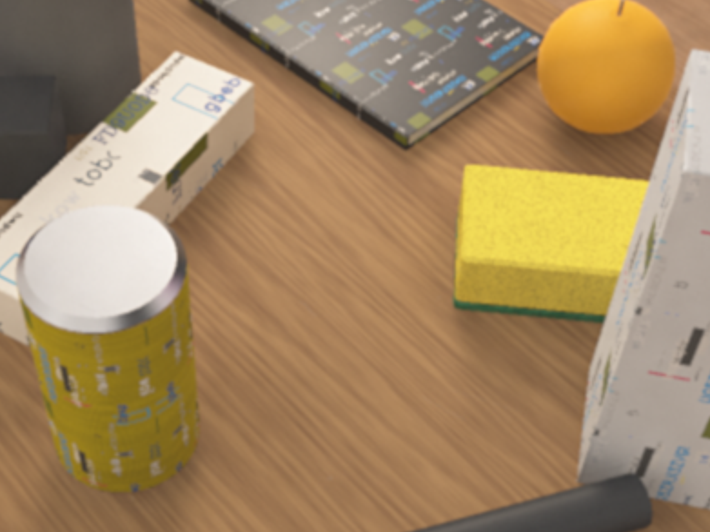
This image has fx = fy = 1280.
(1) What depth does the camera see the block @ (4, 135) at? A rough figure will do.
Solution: approx. 64 cm
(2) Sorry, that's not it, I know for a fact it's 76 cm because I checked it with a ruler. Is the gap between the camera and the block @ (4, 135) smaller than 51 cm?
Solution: no
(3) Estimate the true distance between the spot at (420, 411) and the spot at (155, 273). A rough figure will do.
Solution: approx. 20 cm
